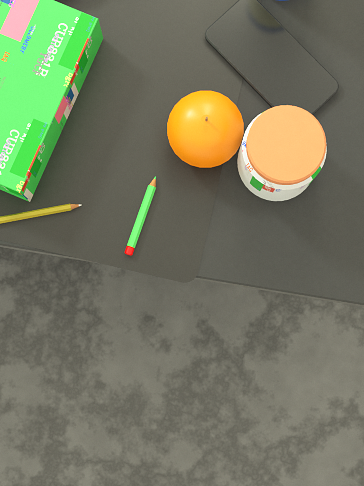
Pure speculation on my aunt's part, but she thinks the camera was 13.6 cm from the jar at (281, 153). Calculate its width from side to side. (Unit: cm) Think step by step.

Distance from the camera ≈ 86.5 cm
Edges: (243, 140), (322, 166)
Size in pixels = sqrt((322 - 243)^2 + (166 - 140)^2) = 83 px
Focal length ≈ 850 px
True size = distance from the camera * size in pixels / focal length = 86.5 * 83 / 850 = 8.4 cm
